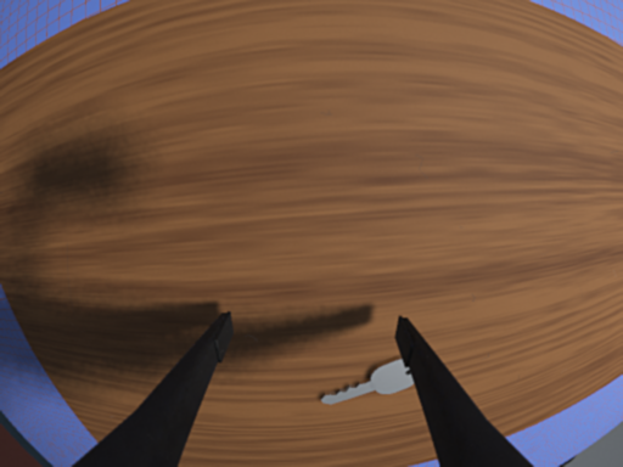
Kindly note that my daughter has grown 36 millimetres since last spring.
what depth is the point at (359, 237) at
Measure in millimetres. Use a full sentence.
The distance between the lens and the point at (359, 237) is 107 millimetres.
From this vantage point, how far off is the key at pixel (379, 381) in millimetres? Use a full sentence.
The key at pixel (379, 381) has a depth from the camera of 129 millimetres.
